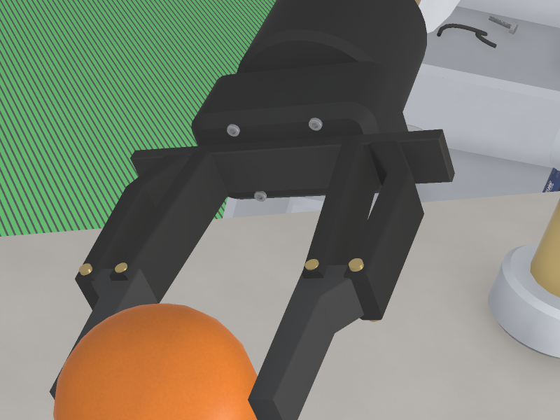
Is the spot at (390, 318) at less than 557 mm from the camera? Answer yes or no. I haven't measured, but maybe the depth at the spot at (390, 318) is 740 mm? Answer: no
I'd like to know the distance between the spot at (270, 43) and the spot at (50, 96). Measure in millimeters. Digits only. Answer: 2199
